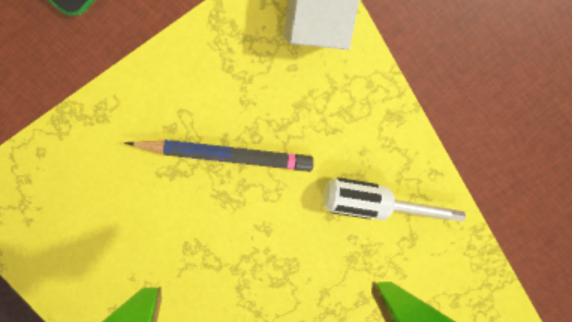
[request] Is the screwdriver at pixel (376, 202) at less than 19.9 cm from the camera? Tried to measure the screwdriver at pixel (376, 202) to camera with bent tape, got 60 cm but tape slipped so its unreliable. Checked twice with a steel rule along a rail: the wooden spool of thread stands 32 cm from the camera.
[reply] No
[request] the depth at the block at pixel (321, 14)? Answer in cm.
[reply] 22.4 cm
